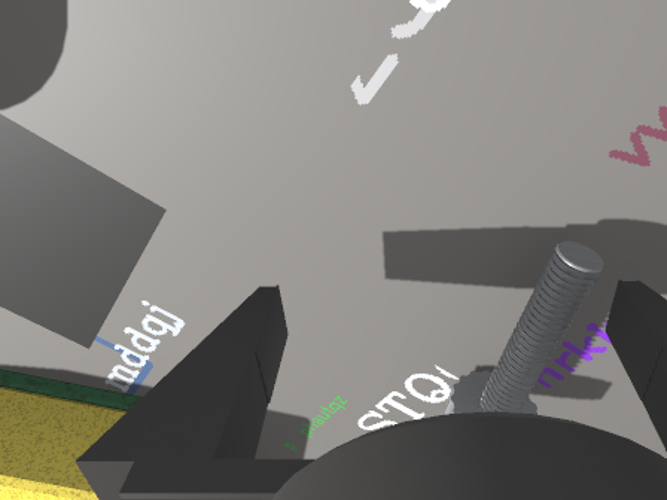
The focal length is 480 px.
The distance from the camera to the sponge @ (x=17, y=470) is 16.9 cm.
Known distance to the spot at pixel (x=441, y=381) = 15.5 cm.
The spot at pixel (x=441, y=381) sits 15.5 cm from the camera.
